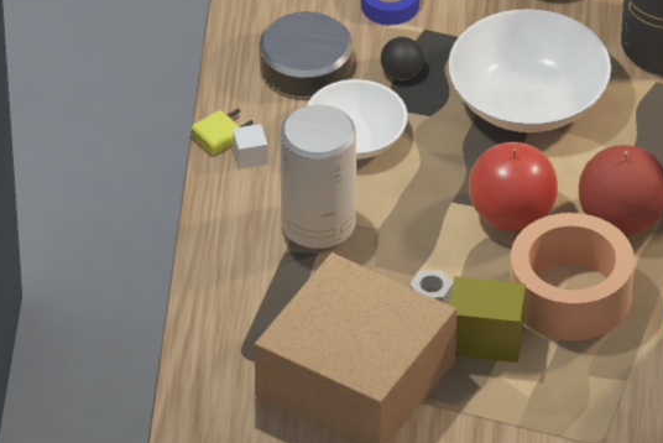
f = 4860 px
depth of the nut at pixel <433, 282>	425 centimeters
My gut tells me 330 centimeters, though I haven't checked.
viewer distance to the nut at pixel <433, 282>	425 centimeters
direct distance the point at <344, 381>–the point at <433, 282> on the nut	20 centimeters
